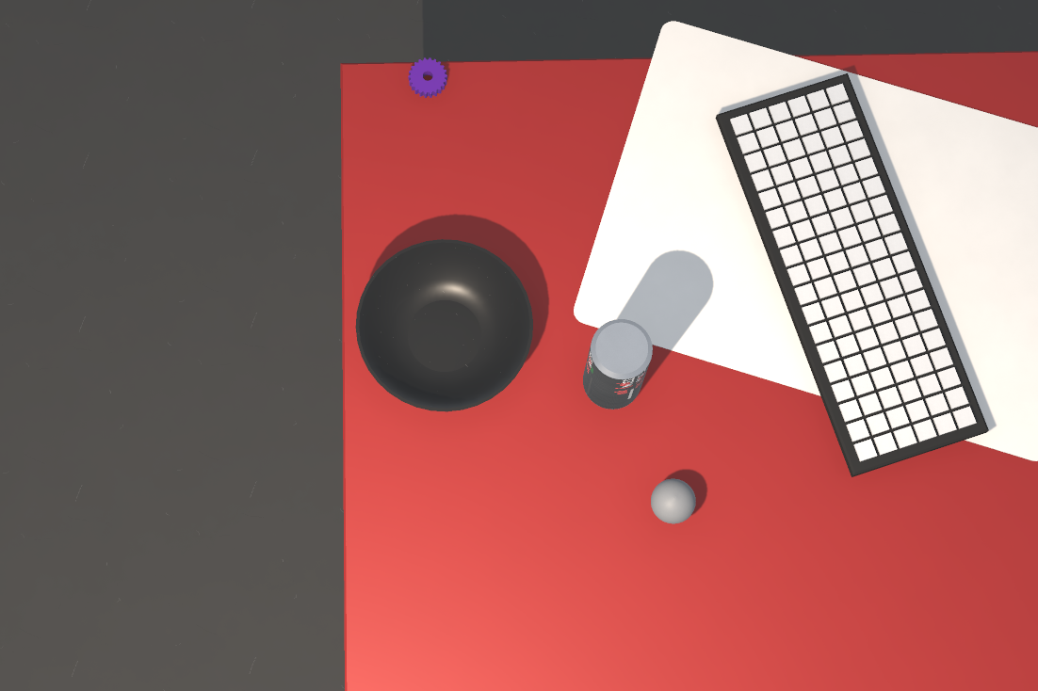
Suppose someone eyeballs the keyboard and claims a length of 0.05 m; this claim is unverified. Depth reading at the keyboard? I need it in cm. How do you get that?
Actual size: about 35.8 cm
Edges: (783, 93), (920, 454)
Size in pixels = sqrt((920 - 783)^2 + (454 - 93)^2) = 386 px
Focal length: about 2340 px
Depth = focal length * actual size / size in pixels = 2340 * 35.8 / 386 = 217.0 cm
